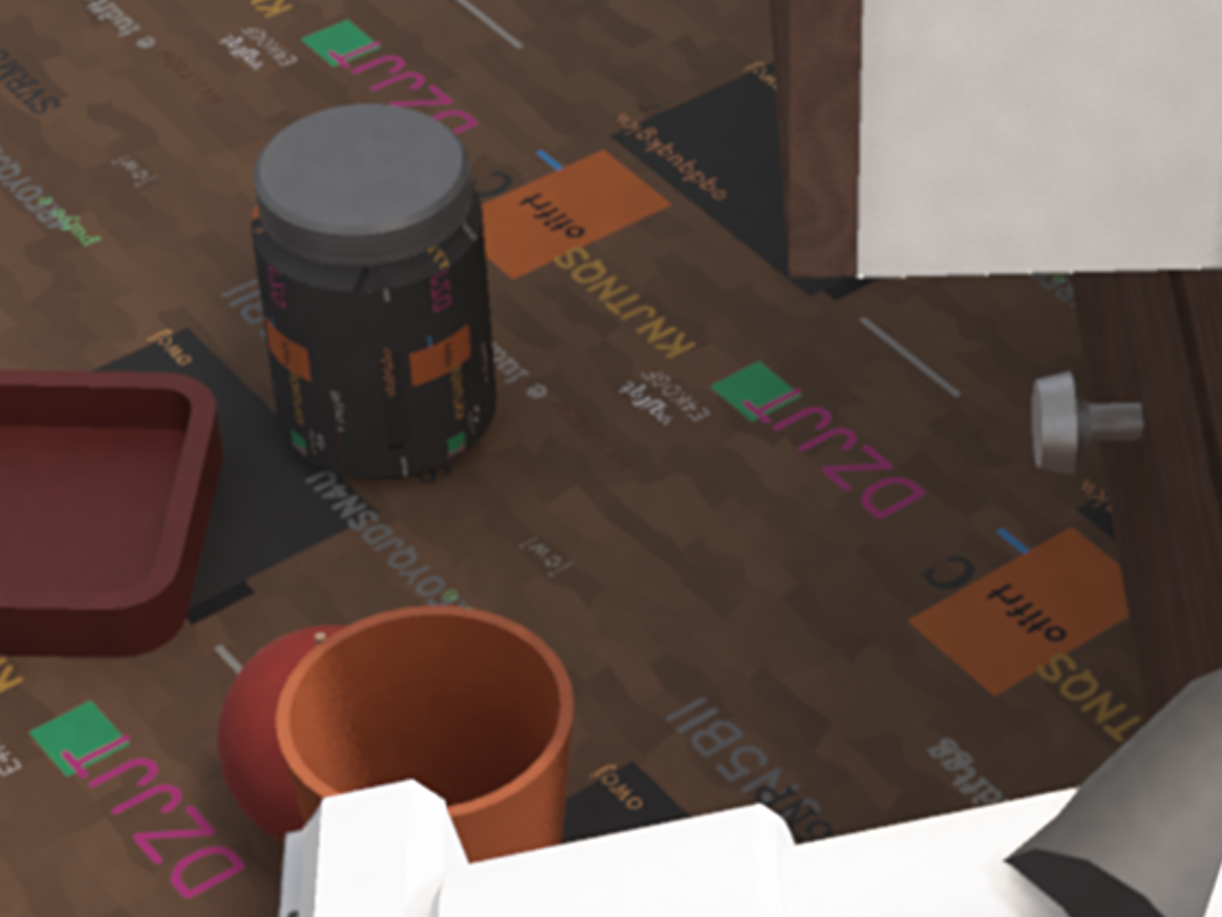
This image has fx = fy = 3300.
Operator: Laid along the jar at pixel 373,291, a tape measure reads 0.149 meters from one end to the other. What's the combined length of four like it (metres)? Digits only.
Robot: 0.596
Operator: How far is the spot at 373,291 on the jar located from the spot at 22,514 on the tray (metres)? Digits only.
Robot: 0.178
